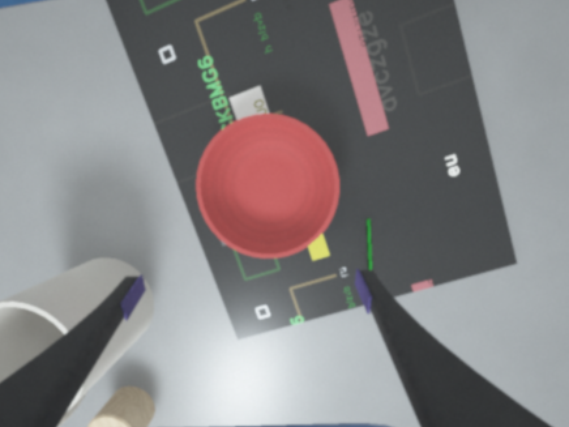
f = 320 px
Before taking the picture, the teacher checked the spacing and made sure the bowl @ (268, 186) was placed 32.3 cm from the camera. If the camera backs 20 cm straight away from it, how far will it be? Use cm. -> 52.3
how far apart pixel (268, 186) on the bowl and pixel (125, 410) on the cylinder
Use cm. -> 29.1
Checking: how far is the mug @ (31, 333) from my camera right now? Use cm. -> 30.9
